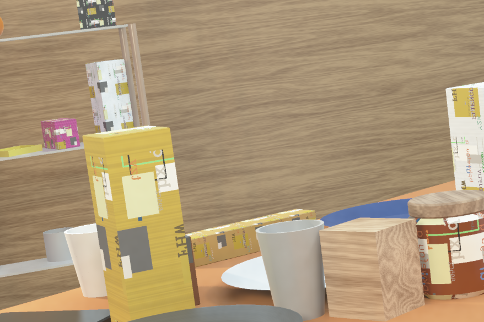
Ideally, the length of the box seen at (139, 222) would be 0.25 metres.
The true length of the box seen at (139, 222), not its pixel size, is 0.182 metres.
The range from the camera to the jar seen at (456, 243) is 1.217 metres.
